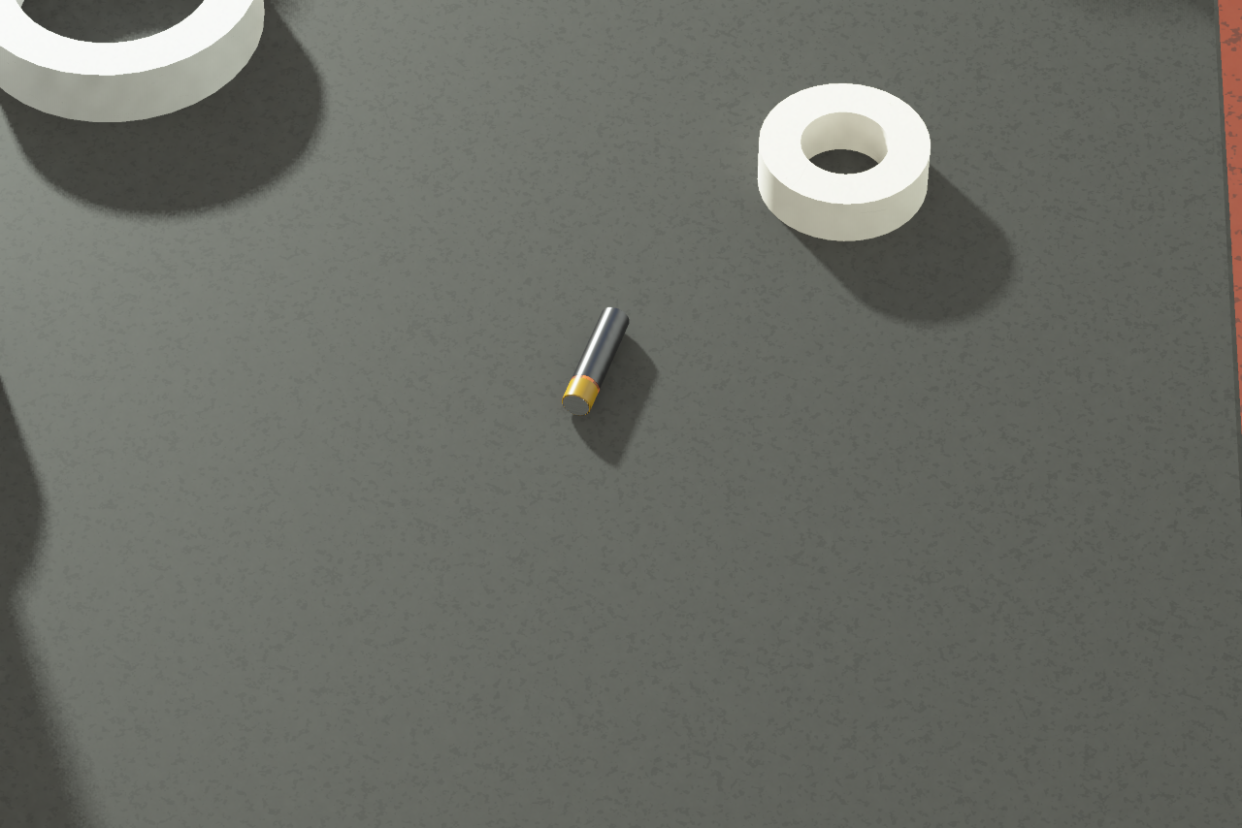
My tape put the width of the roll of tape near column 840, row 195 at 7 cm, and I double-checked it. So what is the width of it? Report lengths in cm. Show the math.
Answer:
Real size: about 7.0 cm (your figure)
So the width is 7.0 cm.
